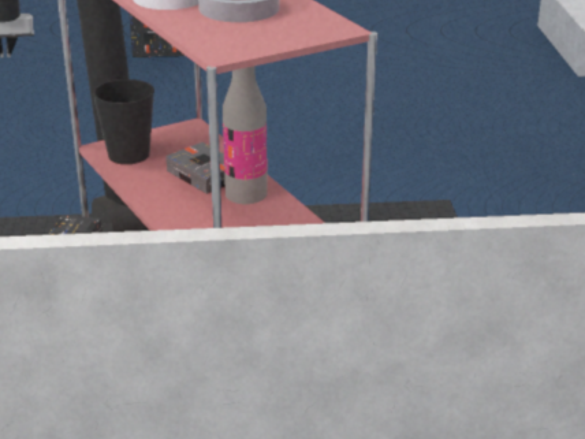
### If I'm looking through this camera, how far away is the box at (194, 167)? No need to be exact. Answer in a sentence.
Relative to the camera, the box at (194, 167) sits at a depth of 152 cm.

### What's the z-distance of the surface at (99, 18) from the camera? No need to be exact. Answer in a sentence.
The camera sees the surface at (99, 18) at a depth of 168 cm.

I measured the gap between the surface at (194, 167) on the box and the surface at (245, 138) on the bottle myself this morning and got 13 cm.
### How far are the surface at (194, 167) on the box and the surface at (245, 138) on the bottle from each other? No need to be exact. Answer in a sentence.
Going straight from the surface at (194, 167) on the box to the surface at (245, 138) on the bottle covers 13 cm.

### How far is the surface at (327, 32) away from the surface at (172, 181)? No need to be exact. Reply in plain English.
Straight-line distance, the surface at (327, 32) to the surface at (172, 181): 45 cm.

